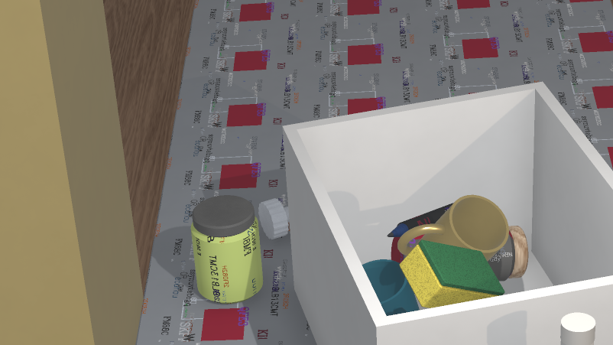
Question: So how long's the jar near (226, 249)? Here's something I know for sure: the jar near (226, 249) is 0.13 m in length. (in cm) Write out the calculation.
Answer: Actual size = 13.0 cm (as stated)
There's nothing to calculate: the length is 13.0 cm.
